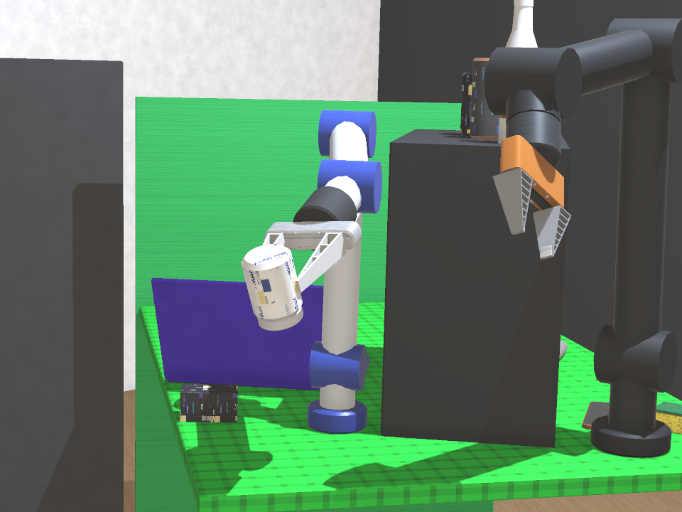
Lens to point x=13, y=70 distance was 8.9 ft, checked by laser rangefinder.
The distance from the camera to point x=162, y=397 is 8.8 ft.
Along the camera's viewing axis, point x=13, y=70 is 8.9 ft out.
